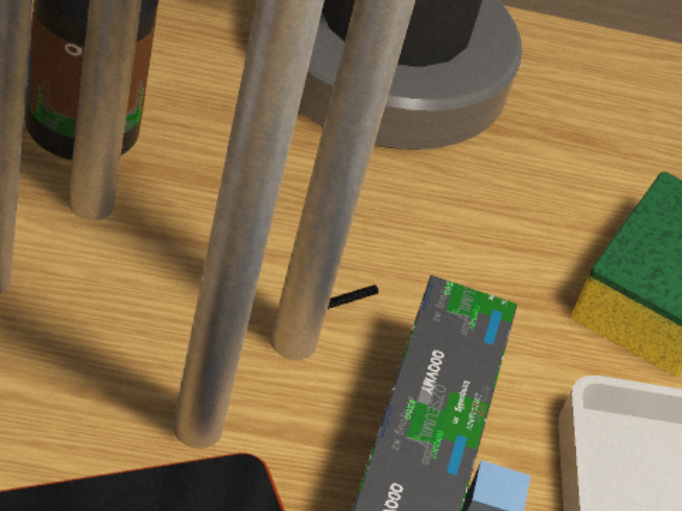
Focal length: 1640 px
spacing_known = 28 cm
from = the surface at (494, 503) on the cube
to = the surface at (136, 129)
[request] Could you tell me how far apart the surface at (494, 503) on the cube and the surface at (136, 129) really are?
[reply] 28 cm
